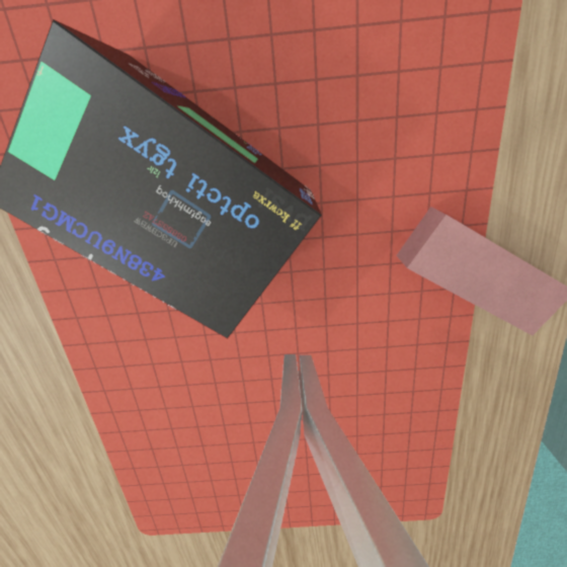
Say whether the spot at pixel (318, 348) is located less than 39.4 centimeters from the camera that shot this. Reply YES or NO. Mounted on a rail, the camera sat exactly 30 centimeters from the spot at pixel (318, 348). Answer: YES
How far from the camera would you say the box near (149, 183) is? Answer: 16.7 centimeters
